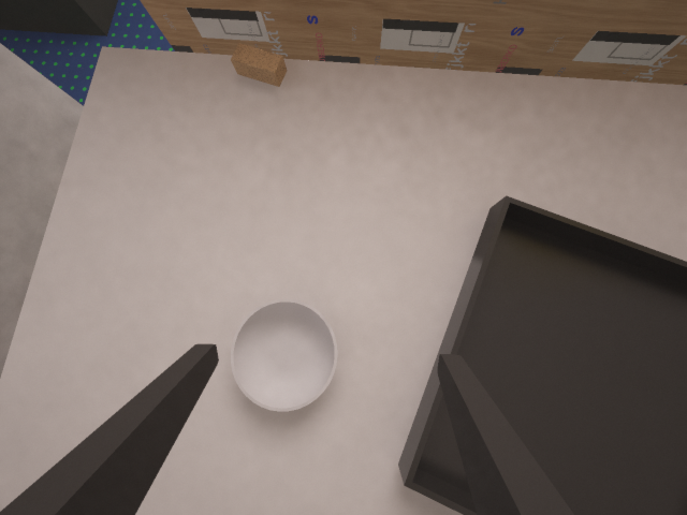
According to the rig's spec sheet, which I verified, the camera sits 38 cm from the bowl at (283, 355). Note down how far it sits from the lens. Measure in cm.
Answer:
38 cm
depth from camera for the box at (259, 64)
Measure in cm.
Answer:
43.4 cm
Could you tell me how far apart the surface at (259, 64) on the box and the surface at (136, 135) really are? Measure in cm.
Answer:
21.8 cm
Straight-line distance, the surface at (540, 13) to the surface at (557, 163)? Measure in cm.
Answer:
30.5 cm
